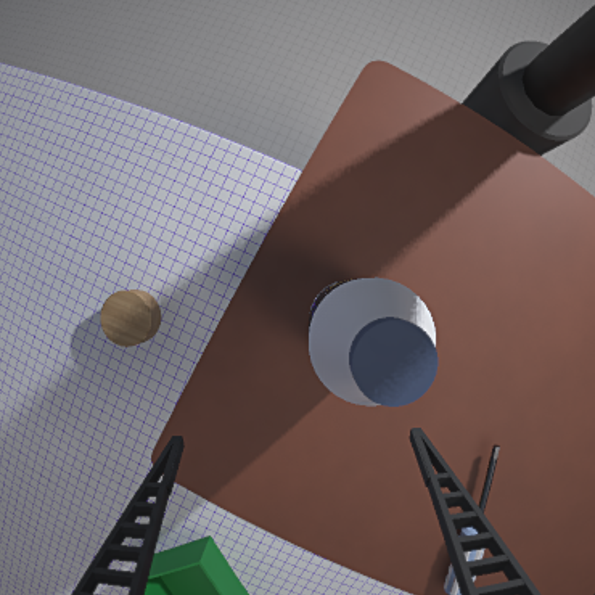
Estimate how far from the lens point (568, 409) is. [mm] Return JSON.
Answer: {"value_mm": 328}
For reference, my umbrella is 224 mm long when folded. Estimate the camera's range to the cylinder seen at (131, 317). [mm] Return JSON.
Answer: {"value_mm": 312}
